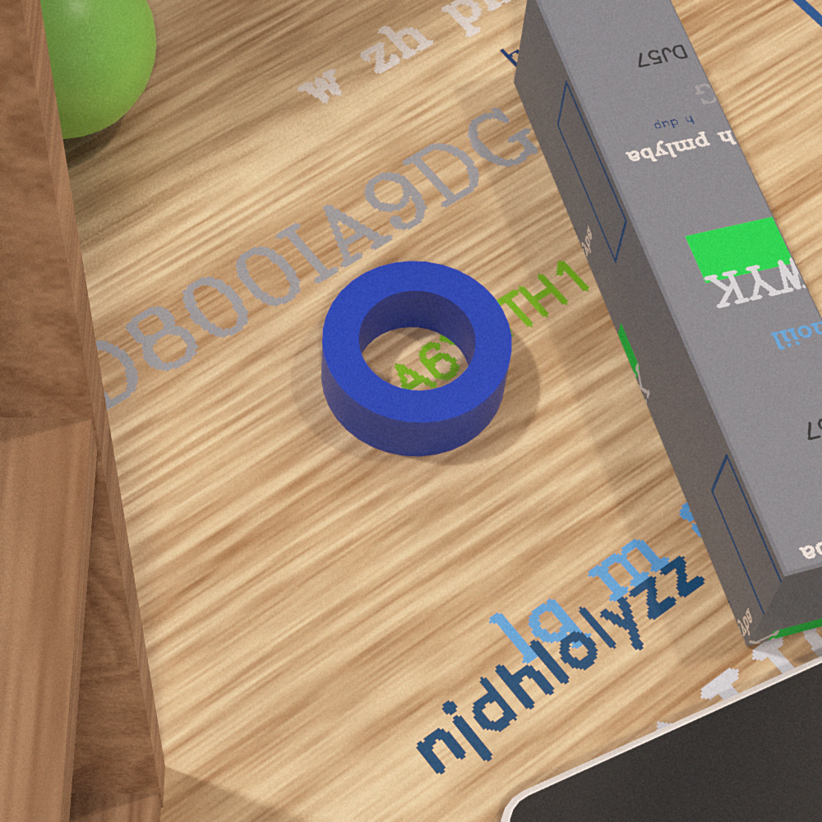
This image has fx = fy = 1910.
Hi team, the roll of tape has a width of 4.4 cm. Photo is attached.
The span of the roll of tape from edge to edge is 4.4 cm.
